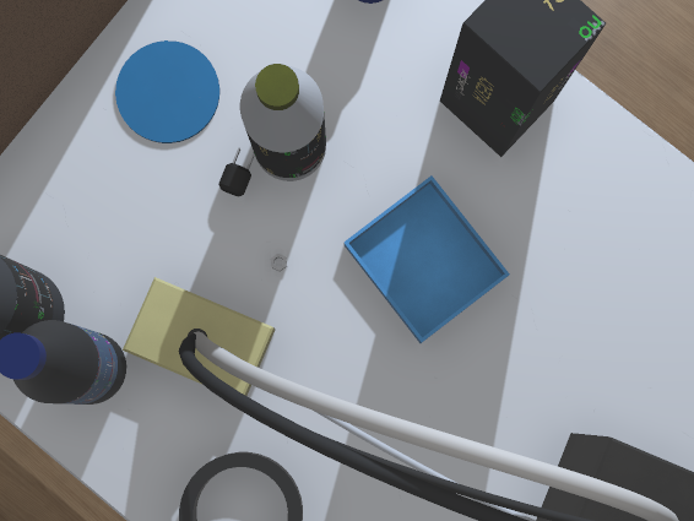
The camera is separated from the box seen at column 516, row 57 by 0.84 meters.
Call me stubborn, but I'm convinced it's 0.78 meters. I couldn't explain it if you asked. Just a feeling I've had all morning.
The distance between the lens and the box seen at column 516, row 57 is 0.84 meters.
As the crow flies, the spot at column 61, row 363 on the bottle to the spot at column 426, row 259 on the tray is 0.33 meters.
